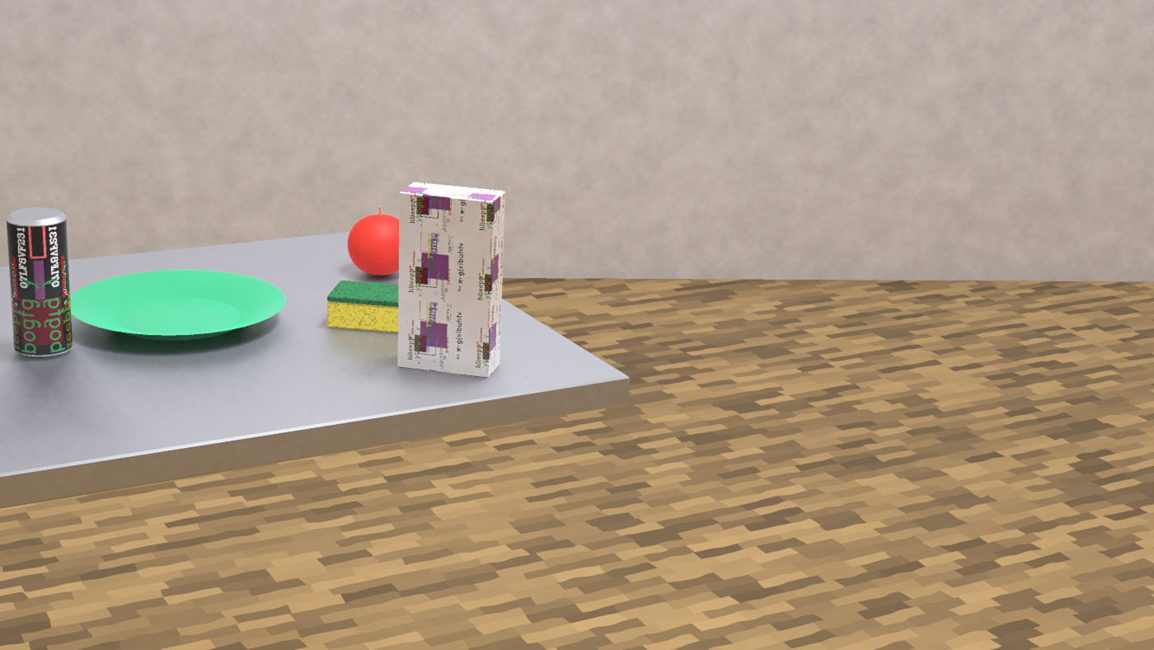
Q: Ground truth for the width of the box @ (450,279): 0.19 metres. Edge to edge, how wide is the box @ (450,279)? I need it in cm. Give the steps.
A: True span ≈ 19.0 cm (as stated)
No estimate is needed, so the answer is 19.0 cm.
